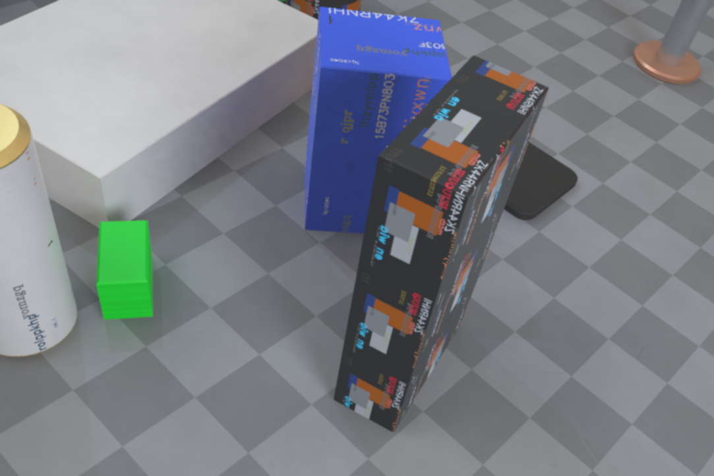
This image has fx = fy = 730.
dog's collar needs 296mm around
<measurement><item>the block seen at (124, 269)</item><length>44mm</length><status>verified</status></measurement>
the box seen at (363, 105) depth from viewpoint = 327mm
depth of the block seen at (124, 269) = 315mm
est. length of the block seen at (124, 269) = 44mm
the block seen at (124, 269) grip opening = 22mm
